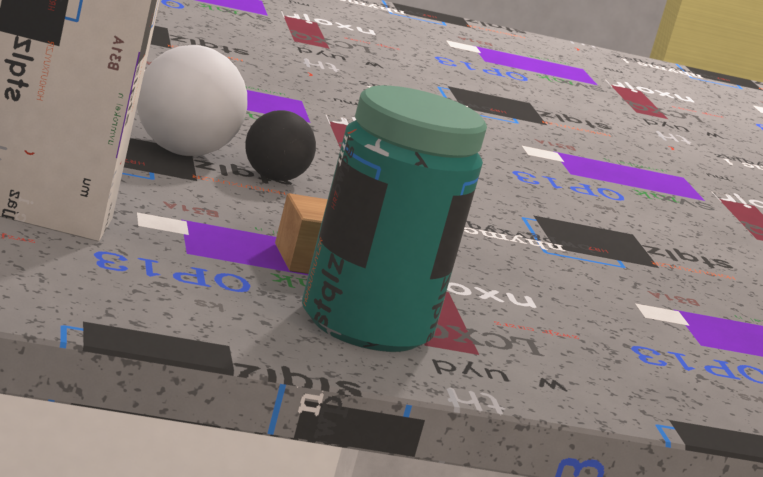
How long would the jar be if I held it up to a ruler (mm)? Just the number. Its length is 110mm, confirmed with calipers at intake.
110

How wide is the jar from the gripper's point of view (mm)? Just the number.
57

